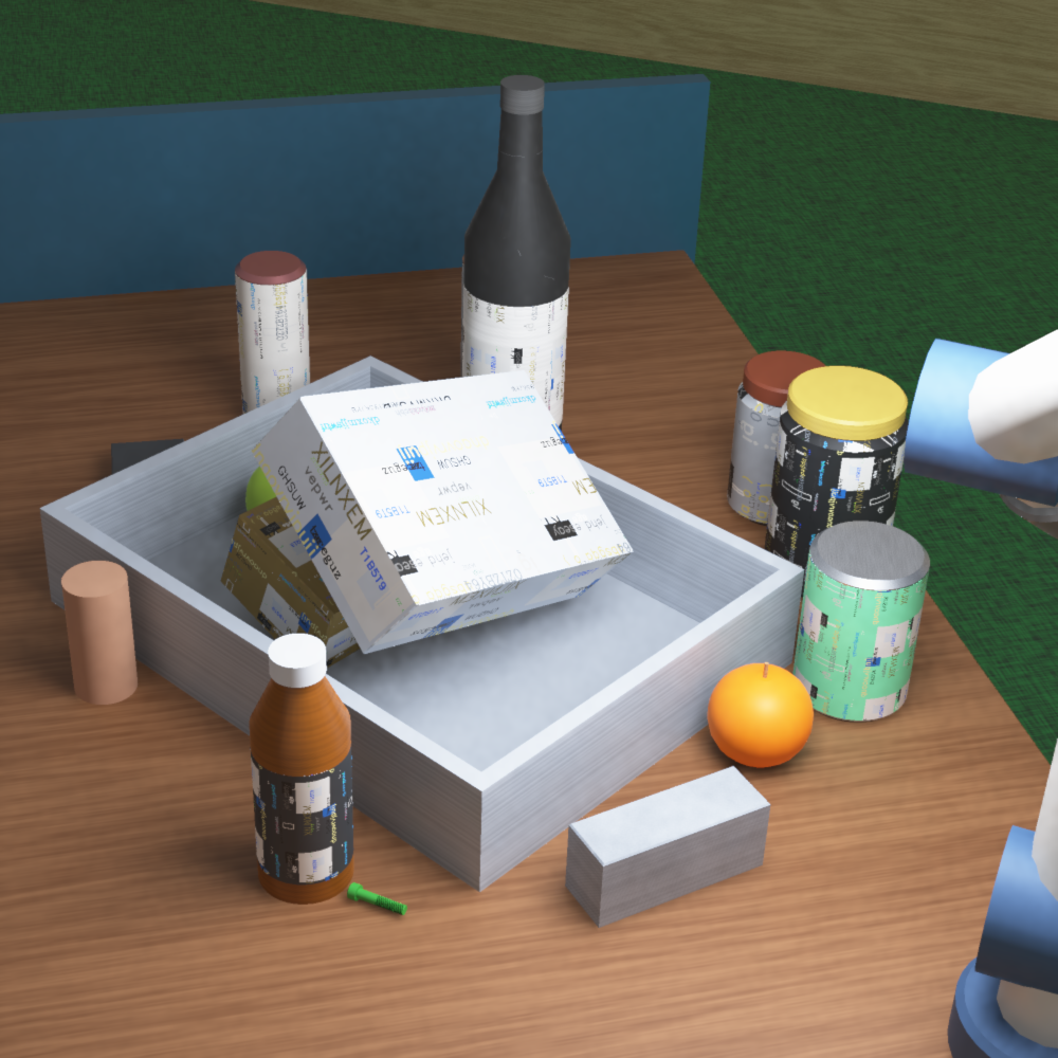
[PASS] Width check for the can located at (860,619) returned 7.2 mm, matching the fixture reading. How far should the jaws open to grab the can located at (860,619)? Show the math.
7.2 mm can't be right, so I'll go by the picture.
Depth ~ 121.4 cm
Edge pixels: (801, 613), (917, 629)
Apparent span = sqrt((917 - 801)**2 + (629 - 613)**2) = 117 px
Focal length ~ 1950 px
True span = depth * apparent span / focal length = 121.4 * 117 / 1950 = 7.3 cm
